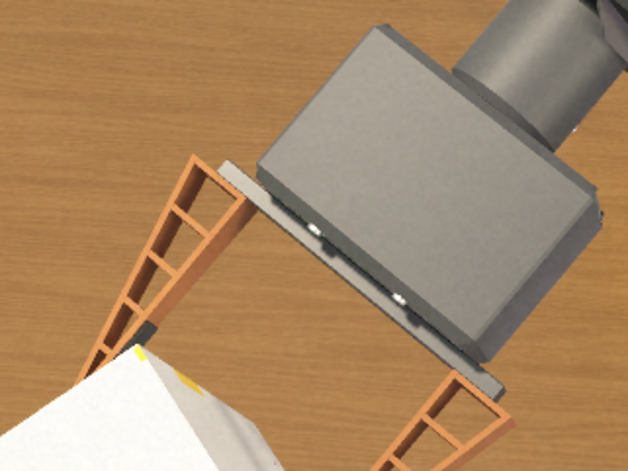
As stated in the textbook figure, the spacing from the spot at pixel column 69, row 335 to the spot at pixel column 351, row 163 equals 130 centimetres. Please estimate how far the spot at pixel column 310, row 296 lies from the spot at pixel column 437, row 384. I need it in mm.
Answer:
It comes to 129mm.
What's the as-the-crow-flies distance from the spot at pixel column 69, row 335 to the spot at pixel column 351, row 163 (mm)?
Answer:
According to the information above, 1300mm.
